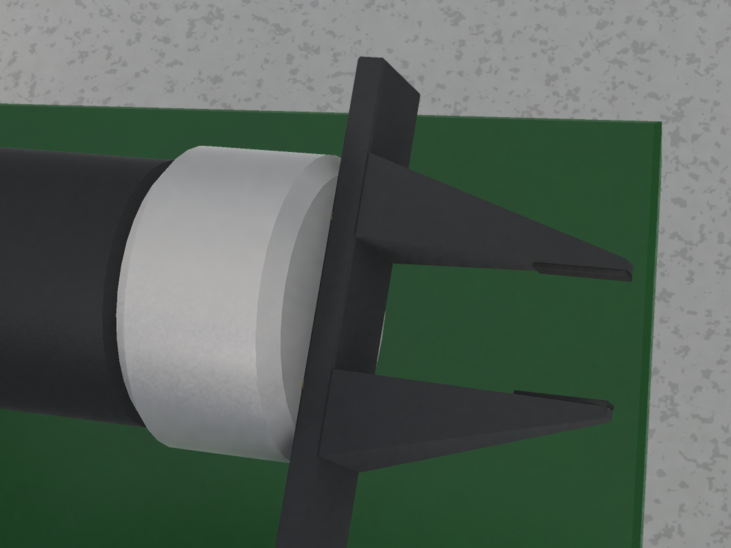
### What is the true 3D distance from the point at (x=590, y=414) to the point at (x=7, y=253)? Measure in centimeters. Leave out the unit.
12

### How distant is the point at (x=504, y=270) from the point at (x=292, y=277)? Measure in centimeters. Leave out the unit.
15.7

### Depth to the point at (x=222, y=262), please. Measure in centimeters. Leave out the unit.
39.4

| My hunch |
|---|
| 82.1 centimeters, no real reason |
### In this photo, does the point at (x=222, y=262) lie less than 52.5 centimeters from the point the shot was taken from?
yes

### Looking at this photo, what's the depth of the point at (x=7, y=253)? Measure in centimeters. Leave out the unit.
41.5

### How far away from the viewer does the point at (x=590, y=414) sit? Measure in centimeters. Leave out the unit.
39.3

